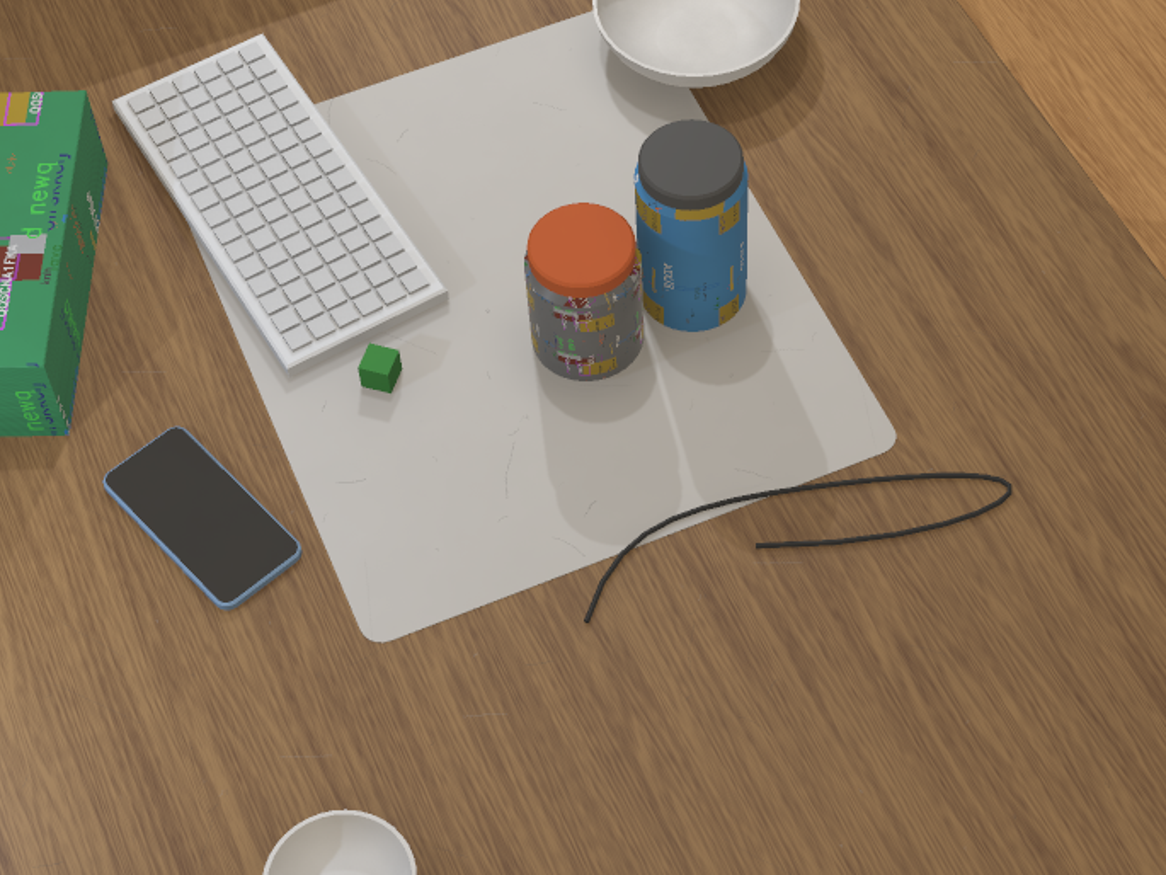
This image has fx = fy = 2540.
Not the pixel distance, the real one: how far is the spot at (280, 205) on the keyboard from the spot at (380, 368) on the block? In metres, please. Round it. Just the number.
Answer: 0.2
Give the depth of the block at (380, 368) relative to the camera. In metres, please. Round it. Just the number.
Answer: 1.8
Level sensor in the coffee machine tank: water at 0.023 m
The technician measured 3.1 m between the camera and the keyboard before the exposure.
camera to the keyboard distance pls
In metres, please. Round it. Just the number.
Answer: 3.1
